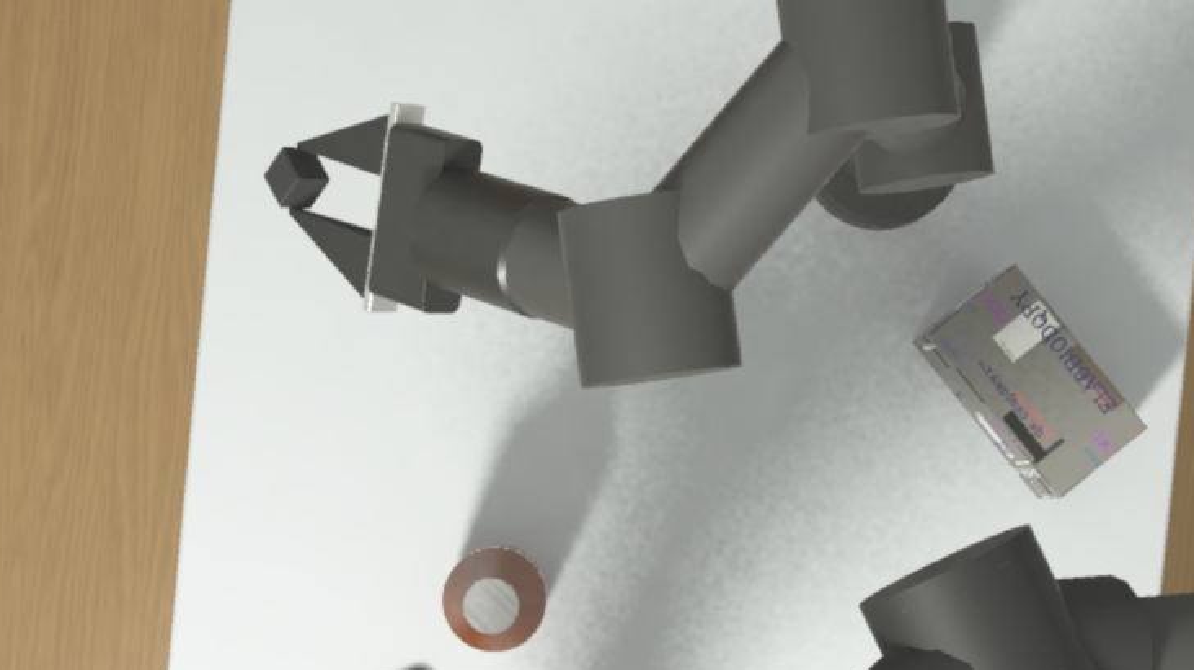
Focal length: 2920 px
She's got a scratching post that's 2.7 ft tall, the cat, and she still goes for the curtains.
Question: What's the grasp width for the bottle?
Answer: ~0.2 ft.

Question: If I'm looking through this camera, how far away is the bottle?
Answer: ~5.2 ft.

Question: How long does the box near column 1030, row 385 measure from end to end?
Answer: ~0.4 ft.

